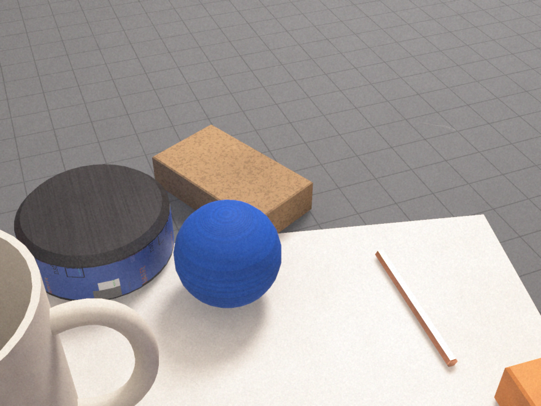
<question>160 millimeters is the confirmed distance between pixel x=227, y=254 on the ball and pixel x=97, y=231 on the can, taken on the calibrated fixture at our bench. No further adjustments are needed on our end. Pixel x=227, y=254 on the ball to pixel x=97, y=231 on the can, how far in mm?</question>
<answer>160 millimeters</answer>
